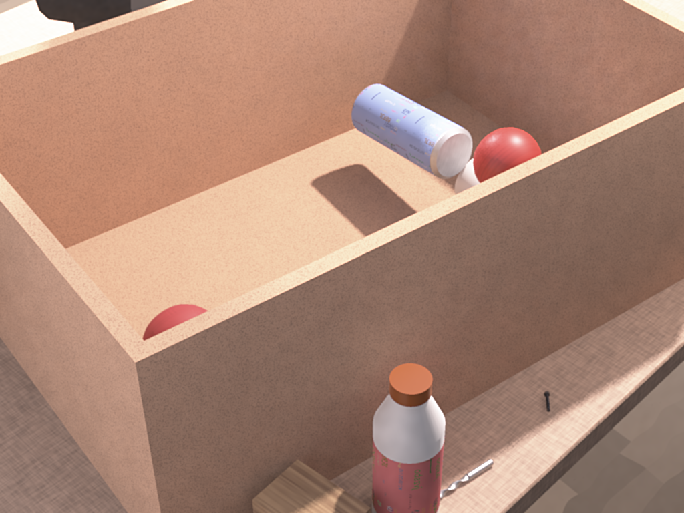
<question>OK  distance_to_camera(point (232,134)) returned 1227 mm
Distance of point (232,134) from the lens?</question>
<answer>1227 mm</answer>
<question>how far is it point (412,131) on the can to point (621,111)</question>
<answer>204 mm</answer>
